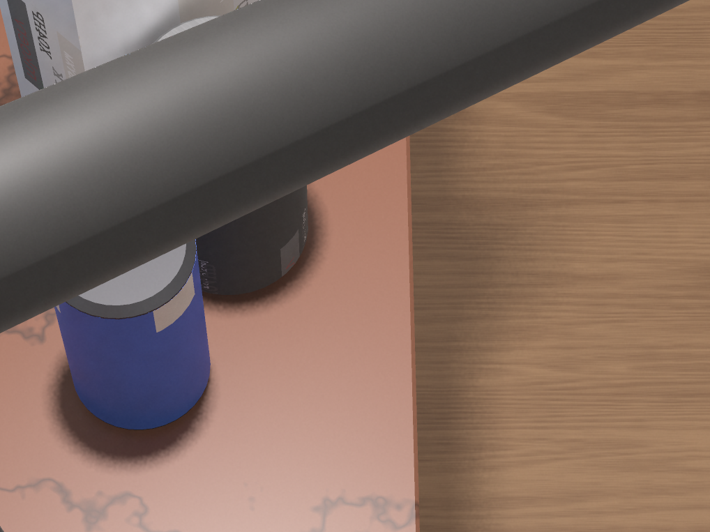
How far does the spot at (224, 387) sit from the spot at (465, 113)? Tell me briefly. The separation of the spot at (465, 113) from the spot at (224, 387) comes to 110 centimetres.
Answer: The answer is 110 centimetres.
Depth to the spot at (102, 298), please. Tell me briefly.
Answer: Depth: 102 centimetres.
